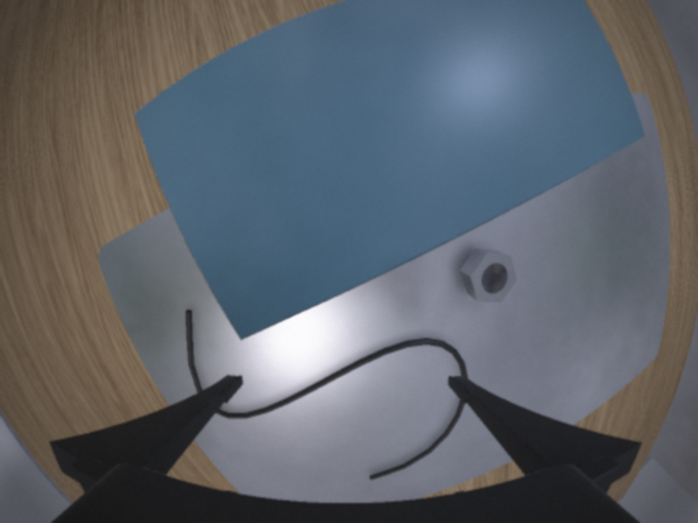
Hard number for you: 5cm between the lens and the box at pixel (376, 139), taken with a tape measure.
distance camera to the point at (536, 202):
13cm.
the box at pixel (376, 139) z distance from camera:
5cm.
